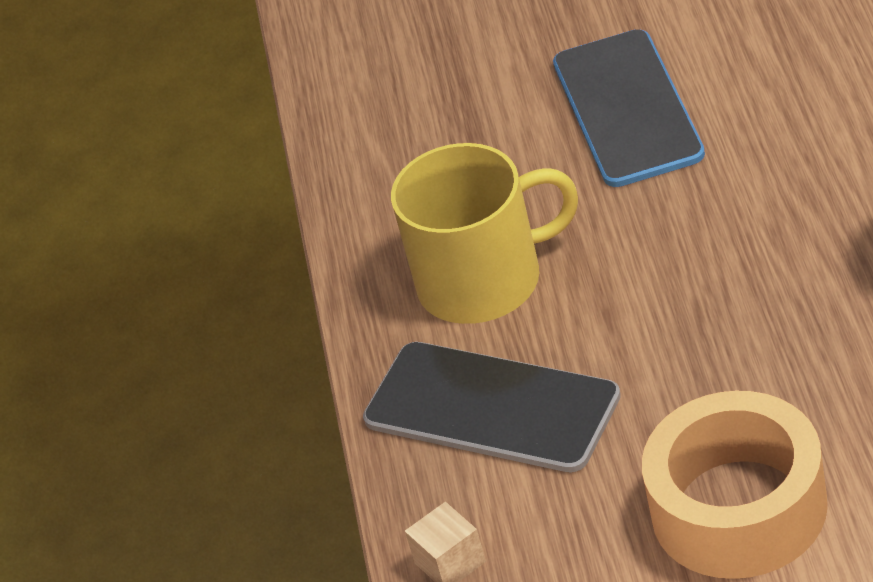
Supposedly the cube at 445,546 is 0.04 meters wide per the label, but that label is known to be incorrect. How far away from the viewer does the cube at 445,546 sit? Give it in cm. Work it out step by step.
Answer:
True size ≈ 4.3 cm
Edges: (418, 566), (473, 526)
Apparent size = √((473 - 418)² + (566 - 526)²) = 68 px
Focal length ≈ 2580 px
Distance from the camera = focal length · true size / apparent size = 2580 · 4.3 / 68 = 163.1 cm
